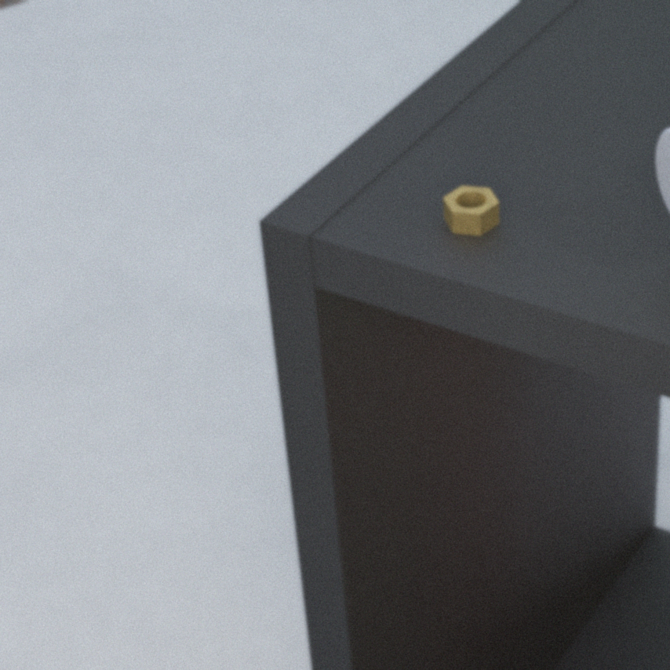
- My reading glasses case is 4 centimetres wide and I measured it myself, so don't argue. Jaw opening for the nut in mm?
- Looks like 14 mm.
